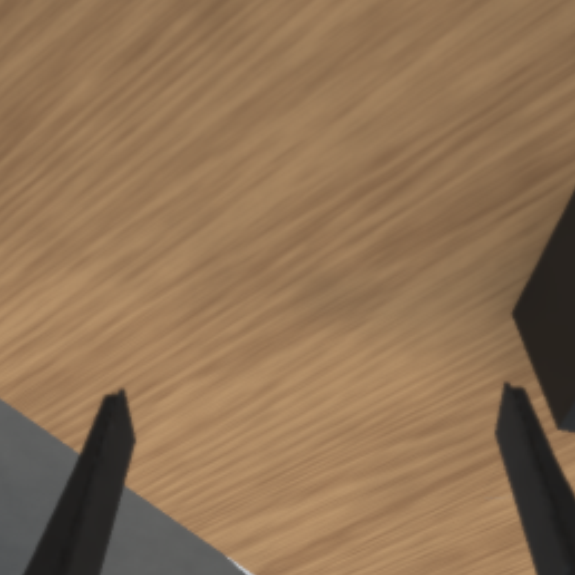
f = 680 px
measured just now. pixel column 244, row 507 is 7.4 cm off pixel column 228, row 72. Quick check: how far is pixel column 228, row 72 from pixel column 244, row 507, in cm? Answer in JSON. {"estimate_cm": 7.4}
